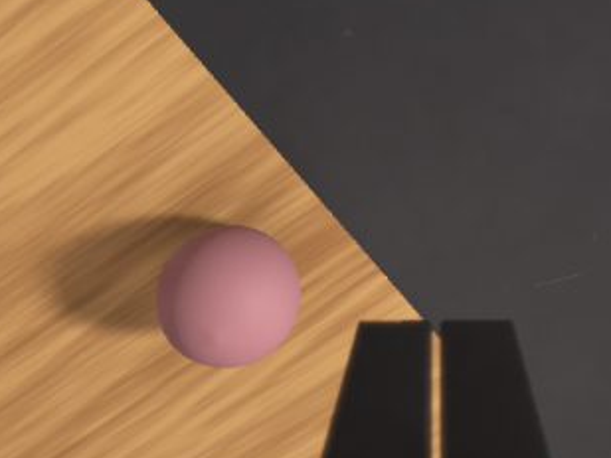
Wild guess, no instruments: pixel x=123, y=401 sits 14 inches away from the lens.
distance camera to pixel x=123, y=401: 12.1 inches
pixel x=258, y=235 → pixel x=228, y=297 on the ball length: 0.9 inches
